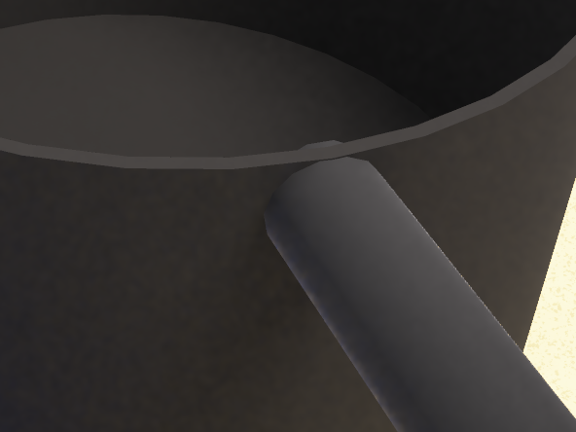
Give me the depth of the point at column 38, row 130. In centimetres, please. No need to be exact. approx. 47 centimeters
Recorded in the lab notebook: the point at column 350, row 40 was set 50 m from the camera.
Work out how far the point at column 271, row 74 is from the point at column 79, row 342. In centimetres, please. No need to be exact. approx. 19 centimeters
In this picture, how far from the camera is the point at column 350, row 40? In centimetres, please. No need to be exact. It looks closer to 50 centimeters, so I'd double-check that 50 m.
